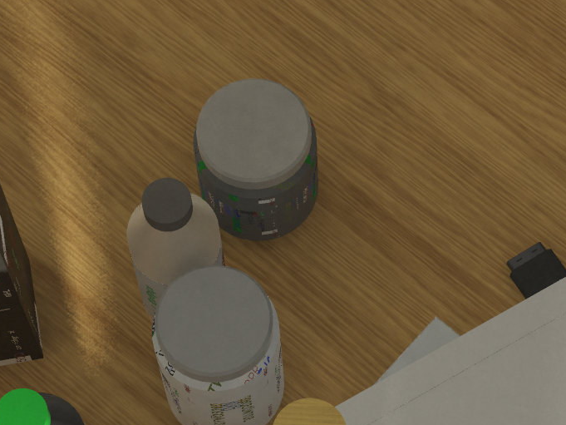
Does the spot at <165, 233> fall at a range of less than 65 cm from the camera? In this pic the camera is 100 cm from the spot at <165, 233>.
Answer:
no
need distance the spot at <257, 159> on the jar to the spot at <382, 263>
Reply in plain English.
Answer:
Straight line: 10 cm.
